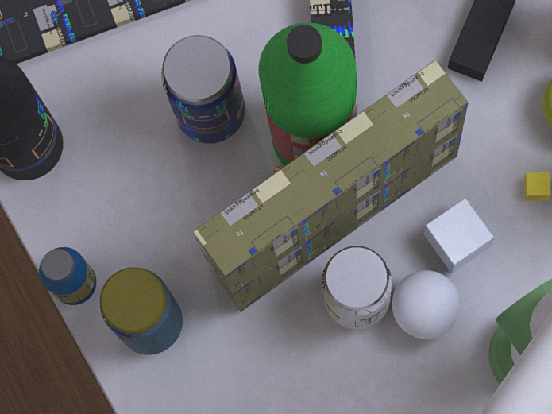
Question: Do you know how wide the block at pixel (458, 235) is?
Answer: About 0.05 m.

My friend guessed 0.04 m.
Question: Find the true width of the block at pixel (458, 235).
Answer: About 0.05 m.

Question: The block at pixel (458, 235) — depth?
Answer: About 1.67 m.

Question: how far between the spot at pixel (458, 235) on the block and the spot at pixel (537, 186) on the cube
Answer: About 0.1 m.

